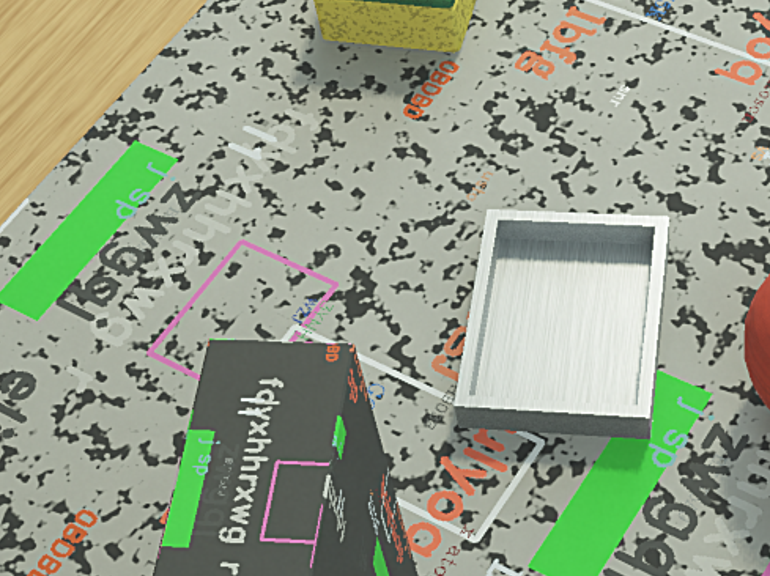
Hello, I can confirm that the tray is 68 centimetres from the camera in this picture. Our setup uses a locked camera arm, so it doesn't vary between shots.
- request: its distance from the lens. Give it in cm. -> 68 centimetres
